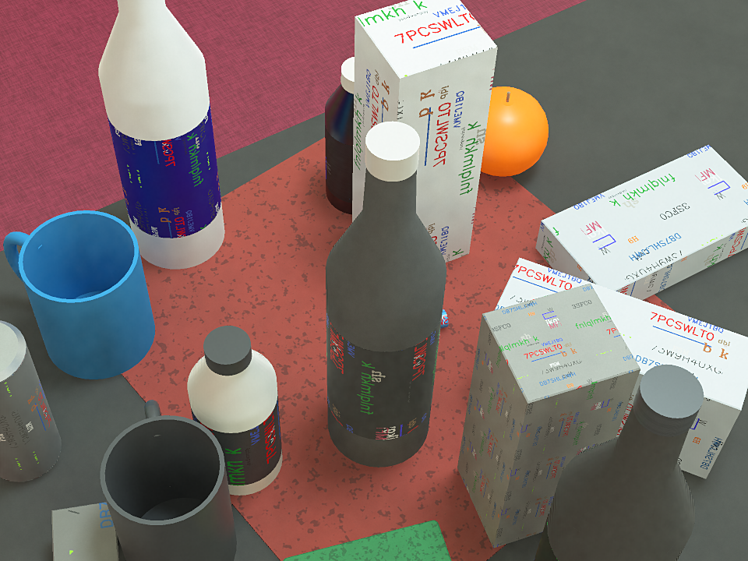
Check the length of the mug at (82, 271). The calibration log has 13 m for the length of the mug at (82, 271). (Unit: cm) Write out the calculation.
13 m can't be right, so I'll go by the picture.
Distance from the camera ≈ 89.7 cm
Edges: (59, 215), (117, 374)
Span in the image = √((117 - 59)² + (374 - 215)²) = 169 px
Focal length ≈ 1190 px
Actual span = distance from the camera × span in the image / focal length = 89.7 × 169 / 1190 = 12.7 cm
